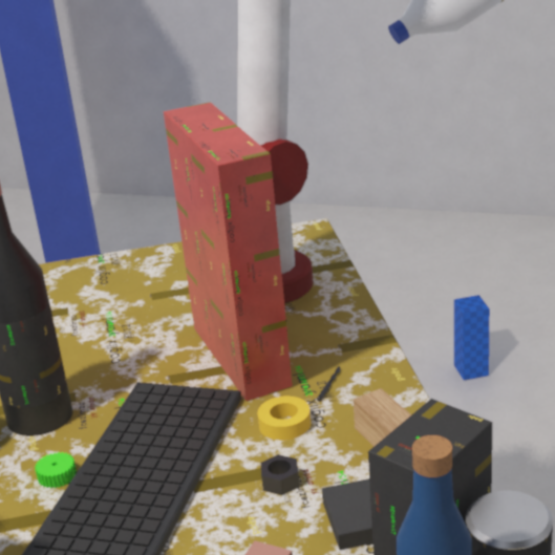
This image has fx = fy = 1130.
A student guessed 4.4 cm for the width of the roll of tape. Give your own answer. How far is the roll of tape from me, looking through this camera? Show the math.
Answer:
Real span ~ 5.8 cm
Opposite edges: (258, 418), (310, 418)
Apparent span = 310 - 258 = 52 px
Depth = focal length * real span / apparent span = 1130 * 5.8 / 52 = 126.0 cm
